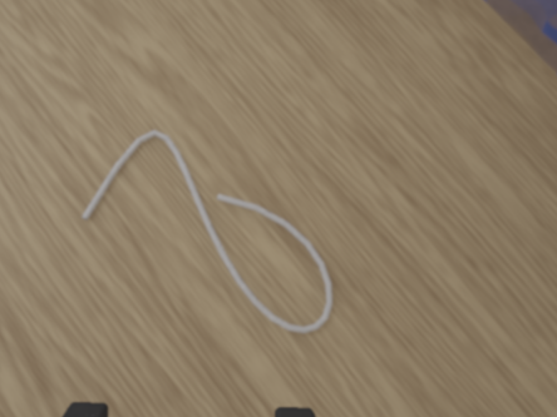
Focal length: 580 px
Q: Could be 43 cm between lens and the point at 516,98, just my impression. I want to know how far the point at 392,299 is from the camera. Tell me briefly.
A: 45.7 cm.
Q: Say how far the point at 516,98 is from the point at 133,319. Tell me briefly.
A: roughly 39 cm
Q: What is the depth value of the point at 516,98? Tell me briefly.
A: About 53.8 cm from the camera.
